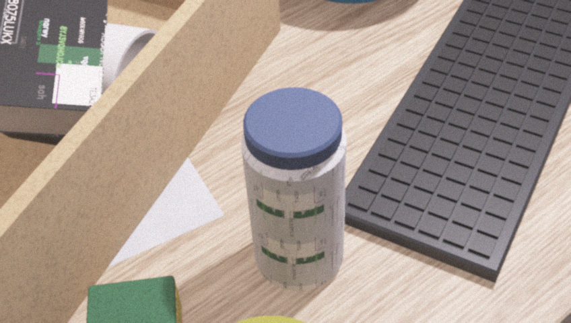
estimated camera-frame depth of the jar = 46 centimeters.
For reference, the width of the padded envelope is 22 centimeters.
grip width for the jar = 6 centimeters.
